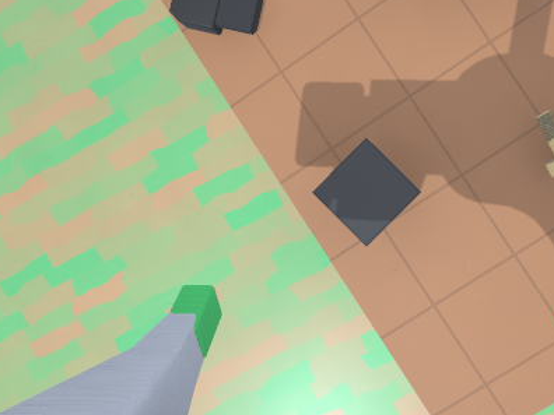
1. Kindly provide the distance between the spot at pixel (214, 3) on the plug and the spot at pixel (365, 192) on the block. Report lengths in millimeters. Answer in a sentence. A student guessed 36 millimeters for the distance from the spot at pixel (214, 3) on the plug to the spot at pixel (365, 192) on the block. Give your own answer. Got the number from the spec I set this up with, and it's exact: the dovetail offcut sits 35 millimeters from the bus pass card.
Measured point to point, the spot at pixel (214, 3) on the plug and the spot at pixel (365, 192) on the block are 117 millimeters apart.
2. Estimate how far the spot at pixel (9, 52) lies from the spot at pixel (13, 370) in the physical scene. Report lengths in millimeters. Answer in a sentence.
Measured point to point, the spot at pixel (13, 370) and the spot at pixel (9, 52) are 165 millimeters apart.
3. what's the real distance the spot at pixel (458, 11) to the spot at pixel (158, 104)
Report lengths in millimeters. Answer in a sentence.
The vector from the spot at pixel (458, 11) to the spot at pixel (158, 104) has a length of 154 millimeters.
